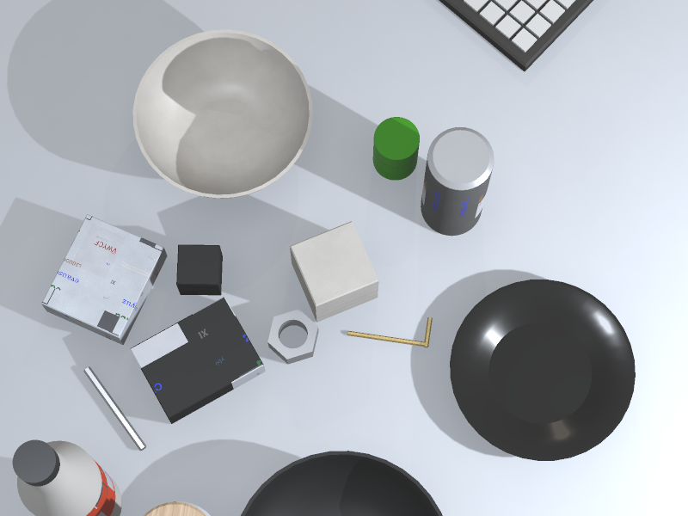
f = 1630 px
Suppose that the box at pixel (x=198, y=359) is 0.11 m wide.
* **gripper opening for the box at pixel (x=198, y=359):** 0.11 m
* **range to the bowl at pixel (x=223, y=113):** 1.77 m
